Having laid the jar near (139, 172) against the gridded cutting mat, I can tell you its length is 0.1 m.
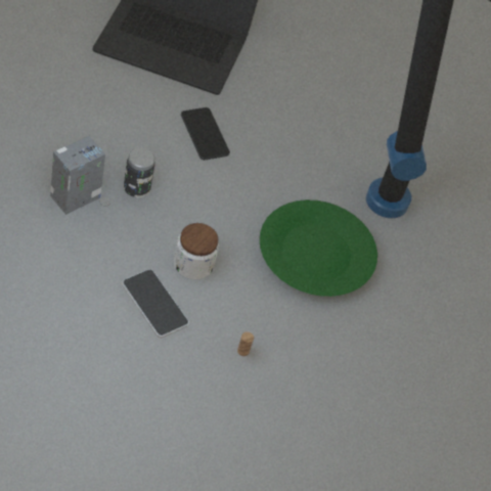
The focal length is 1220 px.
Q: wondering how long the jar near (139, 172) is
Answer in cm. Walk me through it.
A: True size = 10.0 cm, as given
So the length is 10.0 cm.
